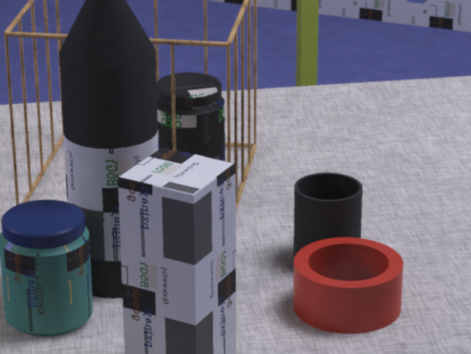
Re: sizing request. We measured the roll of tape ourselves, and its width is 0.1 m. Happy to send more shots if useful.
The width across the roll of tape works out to 0.1 m.
